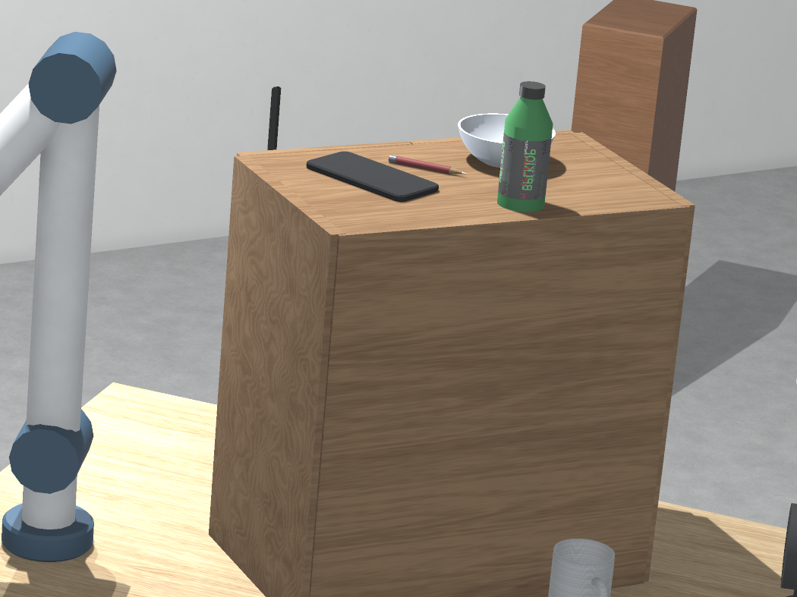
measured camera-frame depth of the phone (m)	3.66
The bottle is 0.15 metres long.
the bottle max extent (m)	0.15
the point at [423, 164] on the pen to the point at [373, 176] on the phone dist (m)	0.09
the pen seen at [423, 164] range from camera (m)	3.62
